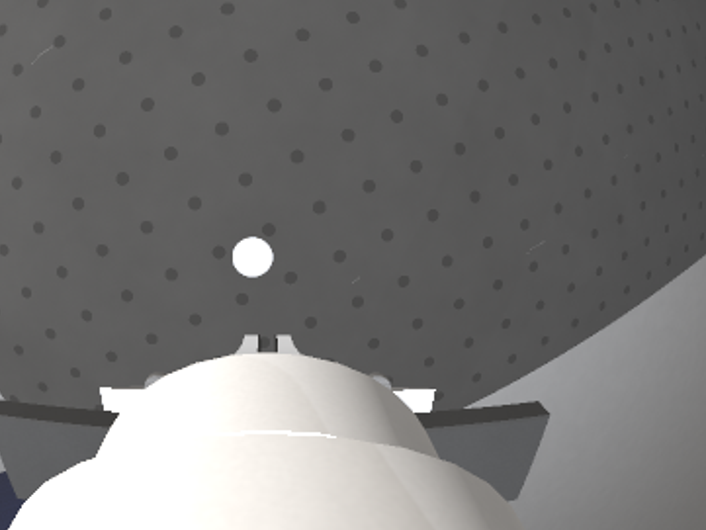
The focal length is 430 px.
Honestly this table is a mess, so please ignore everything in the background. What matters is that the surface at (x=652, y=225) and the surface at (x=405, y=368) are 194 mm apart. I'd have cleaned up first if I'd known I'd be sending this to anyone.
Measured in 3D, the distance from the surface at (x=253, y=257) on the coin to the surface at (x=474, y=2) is 166 mm.
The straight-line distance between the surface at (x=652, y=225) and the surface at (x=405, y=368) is 194 mm.
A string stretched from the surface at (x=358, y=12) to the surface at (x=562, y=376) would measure 1130 mm.
